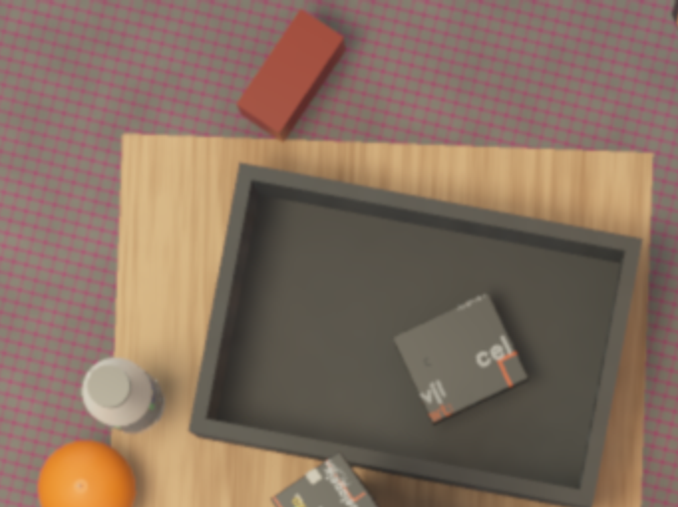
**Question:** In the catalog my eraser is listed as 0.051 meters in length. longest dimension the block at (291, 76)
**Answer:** Around 0.09 meters, longest side.

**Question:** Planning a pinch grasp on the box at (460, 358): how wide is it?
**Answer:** It's about 0.08 meters across.

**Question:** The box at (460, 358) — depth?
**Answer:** 2.09 meters from the camera.

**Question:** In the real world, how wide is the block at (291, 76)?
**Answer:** 0.05 meters or so.

